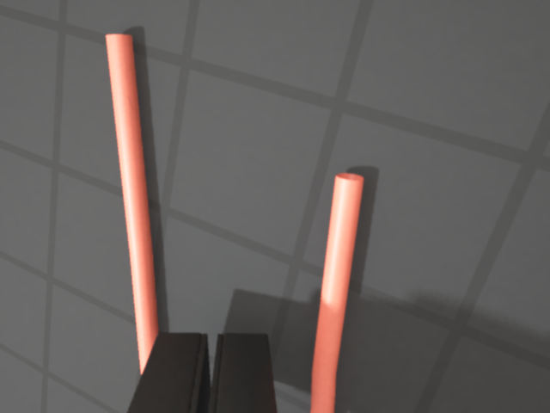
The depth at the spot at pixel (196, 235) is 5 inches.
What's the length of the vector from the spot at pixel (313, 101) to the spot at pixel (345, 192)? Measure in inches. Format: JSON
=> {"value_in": 1}
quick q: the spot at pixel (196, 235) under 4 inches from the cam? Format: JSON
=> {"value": false}
